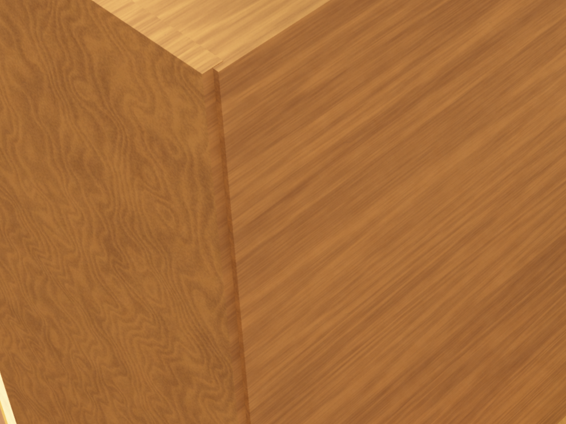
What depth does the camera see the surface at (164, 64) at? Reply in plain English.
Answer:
Somewhere near 0.565 m.
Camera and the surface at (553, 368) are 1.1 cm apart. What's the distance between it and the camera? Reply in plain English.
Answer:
1.1 cm can't be right. It looks like about 1.072 m.
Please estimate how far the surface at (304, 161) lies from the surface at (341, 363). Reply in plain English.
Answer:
About 0.186 m apart.
